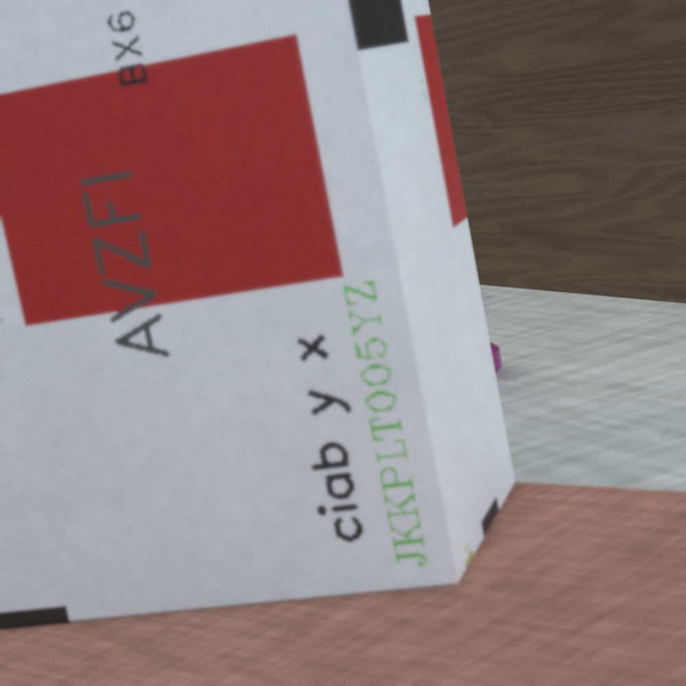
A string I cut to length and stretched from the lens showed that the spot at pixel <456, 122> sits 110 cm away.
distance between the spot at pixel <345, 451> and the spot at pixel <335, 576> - 2.9 cm
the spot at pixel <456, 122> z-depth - 110 cm
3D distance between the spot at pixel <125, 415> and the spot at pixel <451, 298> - 8.2 cm
